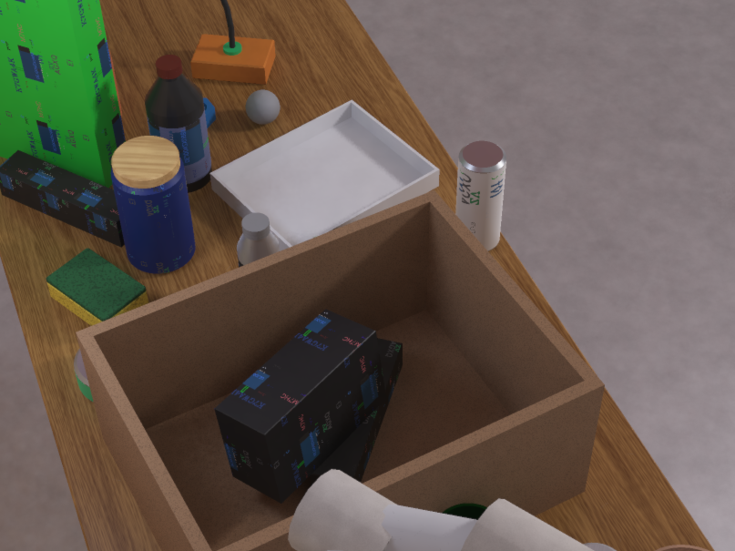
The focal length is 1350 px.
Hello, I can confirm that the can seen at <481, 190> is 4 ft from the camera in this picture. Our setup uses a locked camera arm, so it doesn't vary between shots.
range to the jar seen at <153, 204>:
4 ft
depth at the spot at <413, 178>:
4 ft
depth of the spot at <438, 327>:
4 ft
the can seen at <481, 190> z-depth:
4 ft
